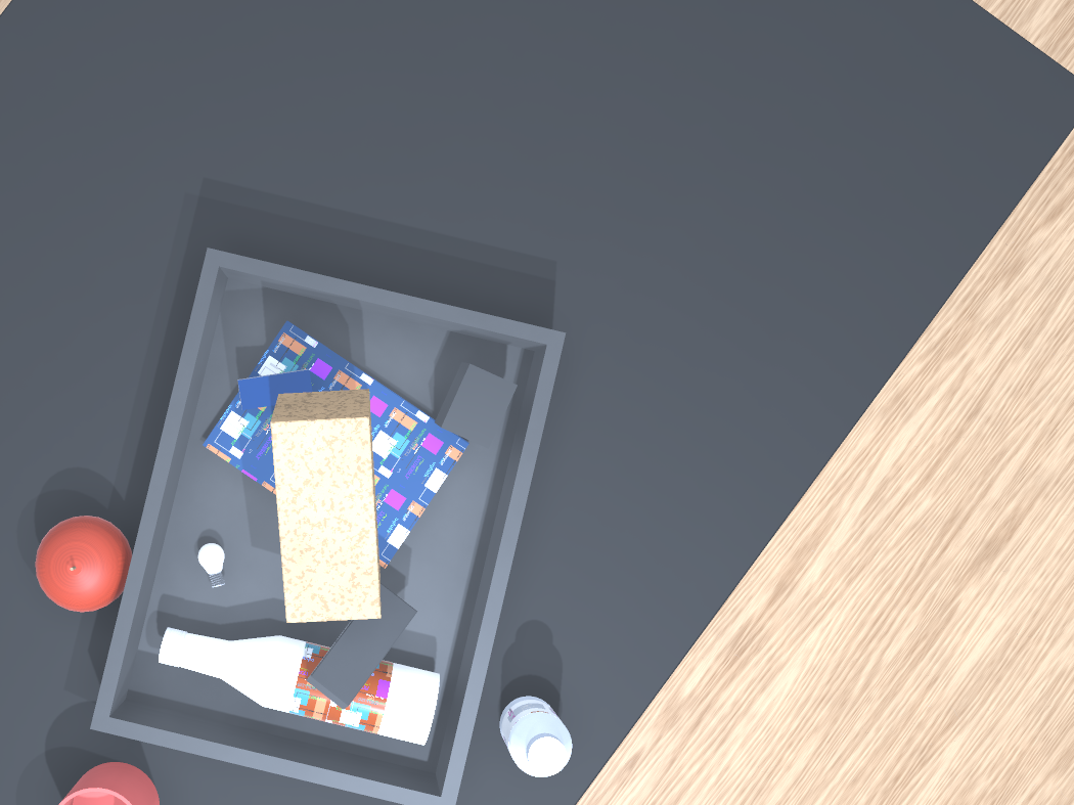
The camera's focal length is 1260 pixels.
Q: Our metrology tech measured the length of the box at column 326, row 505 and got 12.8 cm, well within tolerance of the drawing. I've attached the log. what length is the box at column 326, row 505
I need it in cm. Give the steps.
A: True size = 12.8 cm (your figure)
So the length is 12.8 cm.
